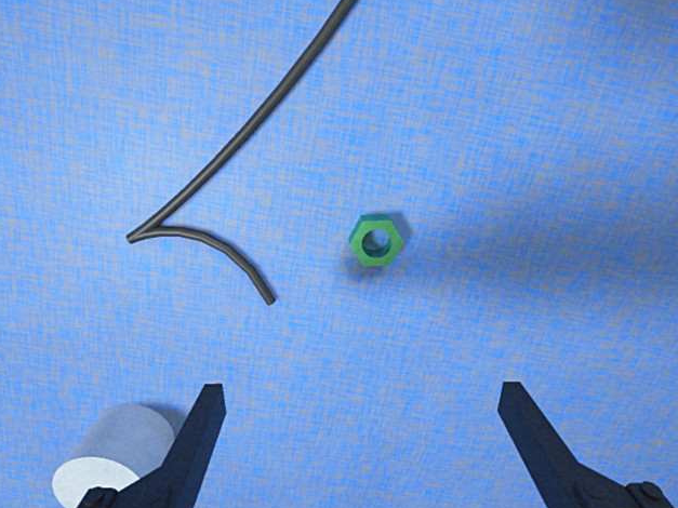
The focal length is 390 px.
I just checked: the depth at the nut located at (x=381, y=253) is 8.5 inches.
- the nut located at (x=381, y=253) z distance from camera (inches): 8.5
